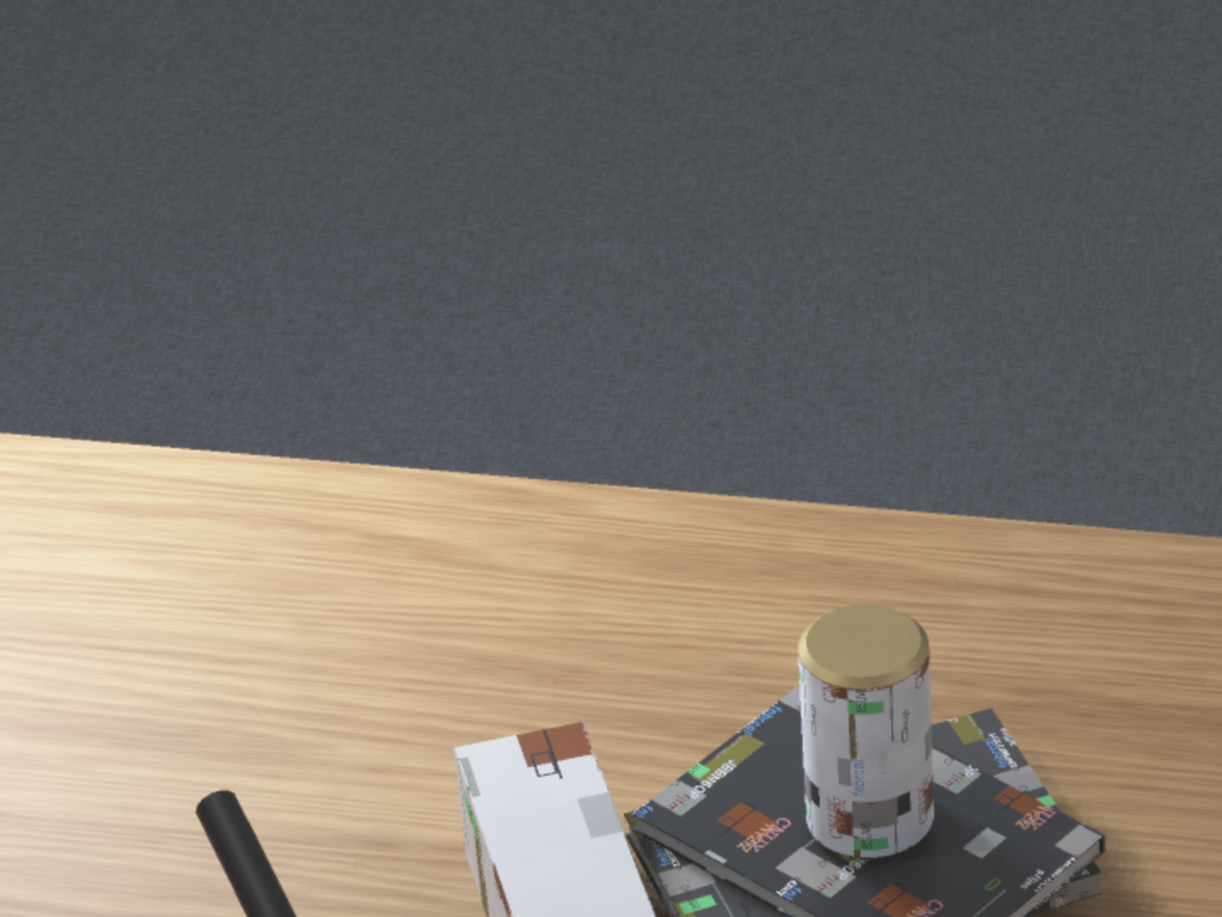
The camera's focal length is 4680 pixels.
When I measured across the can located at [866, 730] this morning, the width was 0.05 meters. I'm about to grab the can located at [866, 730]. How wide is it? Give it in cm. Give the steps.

Real size = 5.0 cm (from the question)
So the width is 5.0 cm.
